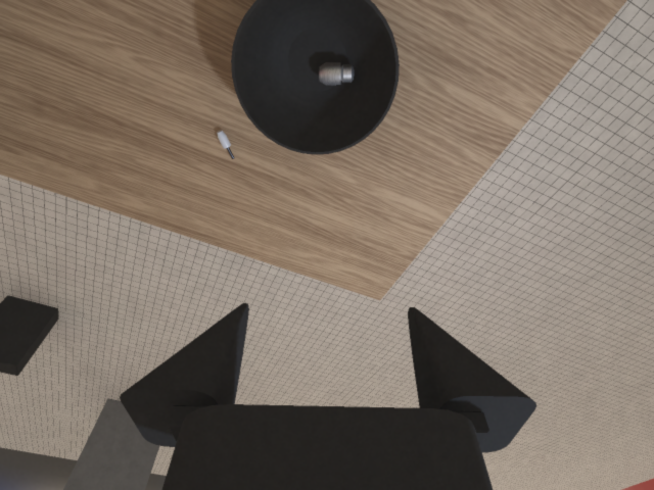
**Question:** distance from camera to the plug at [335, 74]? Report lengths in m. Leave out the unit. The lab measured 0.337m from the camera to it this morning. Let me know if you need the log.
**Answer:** 0.337

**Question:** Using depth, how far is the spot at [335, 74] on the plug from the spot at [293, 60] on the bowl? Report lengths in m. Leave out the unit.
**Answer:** 0.045

